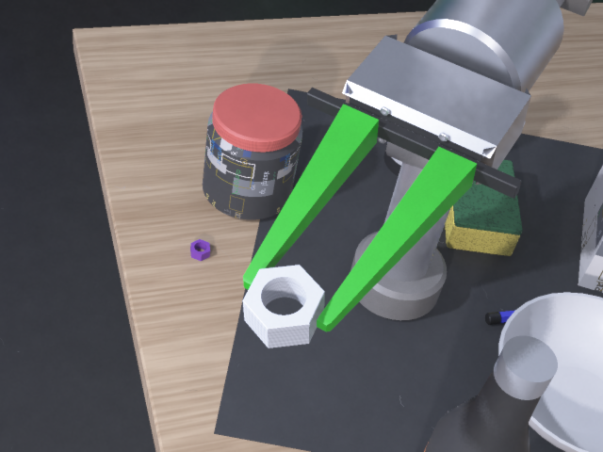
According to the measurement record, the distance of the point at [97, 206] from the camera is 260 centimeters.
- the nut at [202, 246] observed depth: 104.3 centimeters
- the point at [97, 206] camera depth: 260 centimeters
